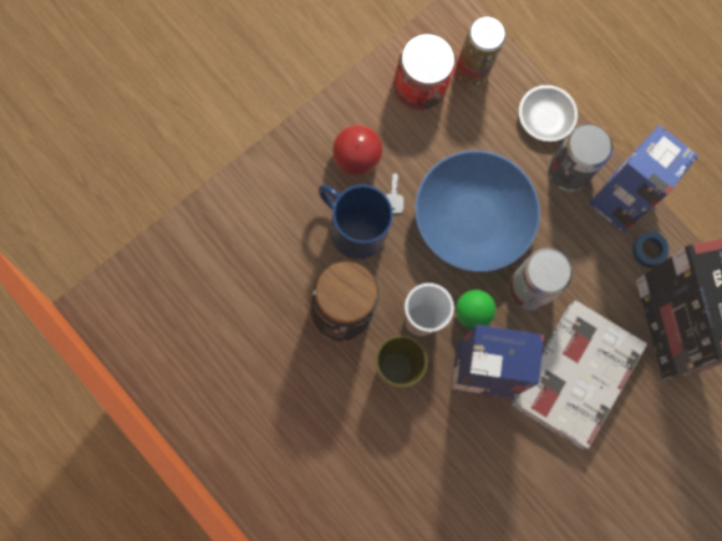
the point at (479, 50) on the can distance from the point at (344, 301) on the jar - 0.42 m.
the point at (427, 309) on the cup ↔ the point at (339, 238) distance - 0.17 m.
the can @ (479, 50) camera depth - 1.59 m.
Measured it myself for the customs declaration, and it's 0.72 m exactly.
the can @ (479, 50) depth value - 0.72 m.
